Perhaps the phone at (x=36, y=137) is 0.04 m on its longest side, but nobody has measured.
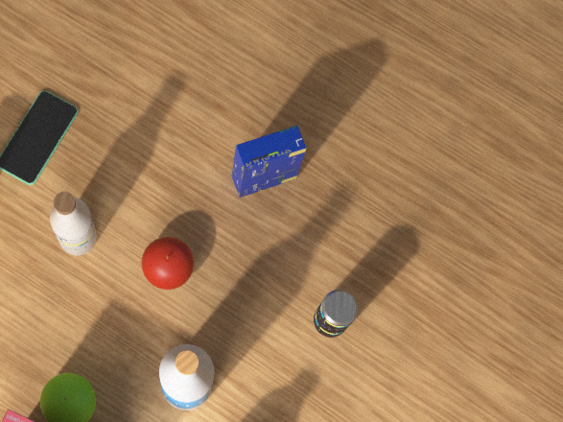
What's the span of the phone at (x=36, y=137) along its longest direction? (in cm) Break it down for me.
Distance ≈ 201.1 cm
Endpoints: (13, 176), (60, 99)
Size in the image = √((60 - 13)² + (176 - 99)²) = 90 px
Focal length ≈ 1250 px
True size = distance × size in the image / focal length = 201.1 × 90 / 1250 = 14.5 cm
